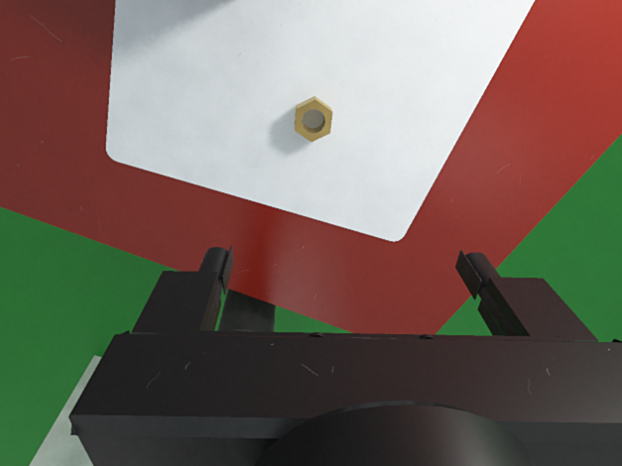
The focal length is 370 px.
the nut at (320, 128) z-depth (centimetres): 39.8
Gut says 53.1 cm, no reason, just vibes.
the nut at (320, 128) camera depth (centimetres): 39.8
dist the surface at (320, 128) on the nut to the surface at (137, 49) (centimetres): 20
